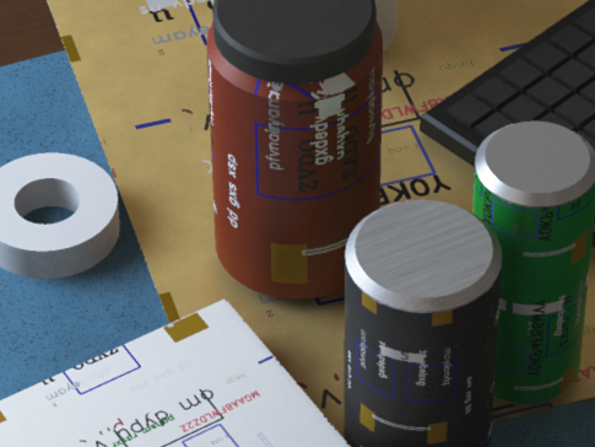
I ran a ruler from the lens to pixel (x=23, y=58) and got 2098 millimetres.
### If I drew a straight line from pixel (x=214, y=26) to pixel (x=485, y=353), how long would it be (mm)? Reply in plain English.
The straight-line distance between pixel (x=214, y=26) and pixel (x=485, y=353) is 144 millimetres.

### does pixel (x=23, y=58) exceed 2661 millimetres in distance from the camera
No

